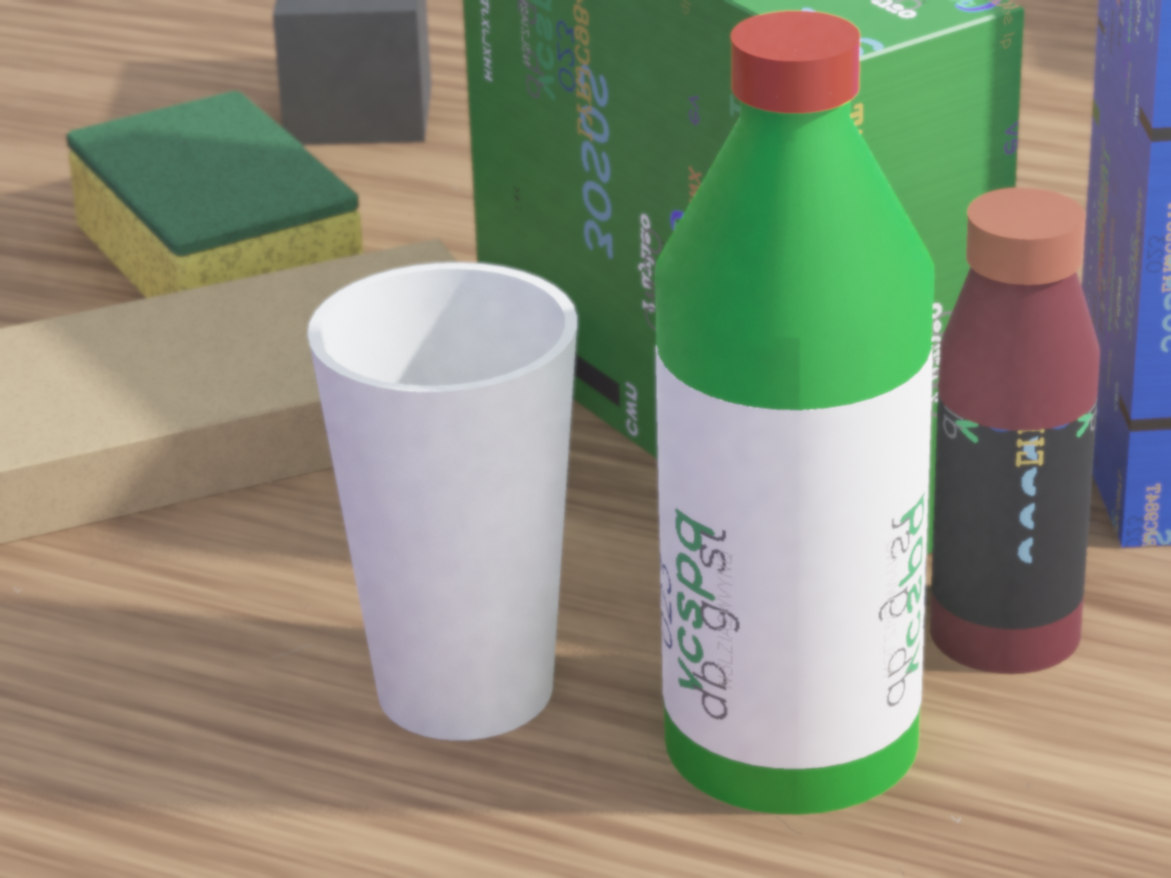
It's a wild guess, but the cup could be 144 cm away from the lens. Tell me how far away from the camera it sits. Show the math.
Real size ≈ 12.6 cm
Opposite edges: (430, 265), (519, 726)
Apparent size = √((519 − 430)² + (726 − 265)²) = 470 px
Focal length ≈ 2980 px
Distance = focal length × real size / apparent size = 2980 × 12.6 / 470 = 79.9 cm
